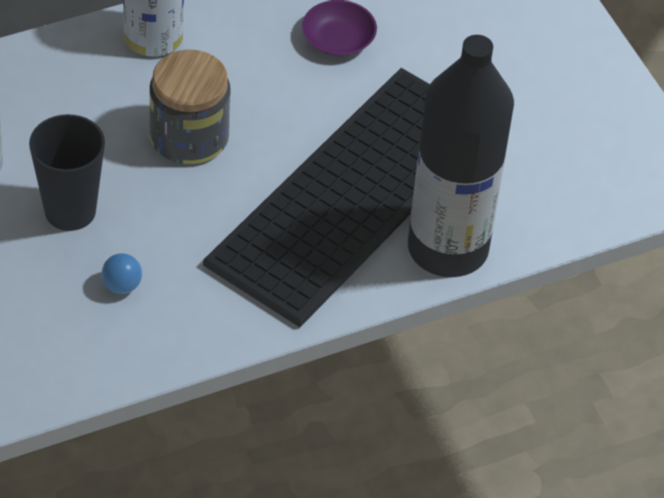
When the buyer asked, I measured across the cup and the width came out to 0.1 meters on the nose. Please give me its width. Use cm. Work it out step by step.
True size ≈ 10.0 cm (as stated)
Answer: 10.0 cm
